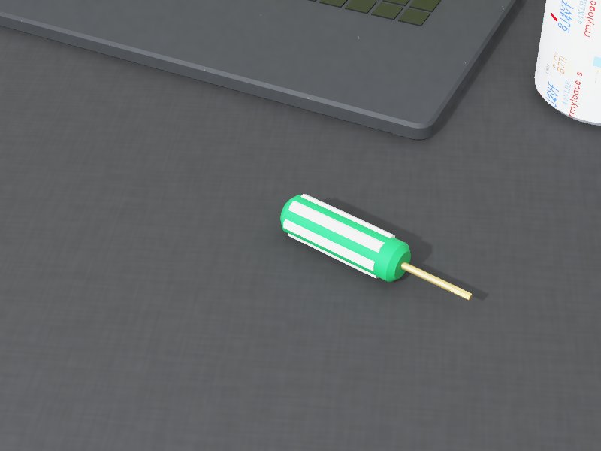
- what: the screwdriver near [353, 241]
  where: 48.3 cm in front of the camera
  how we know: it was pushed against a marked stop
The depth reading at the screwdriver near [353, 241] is 48.3 cm.
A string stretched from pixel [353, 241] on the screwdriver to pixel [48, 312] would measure 15.2 cm.
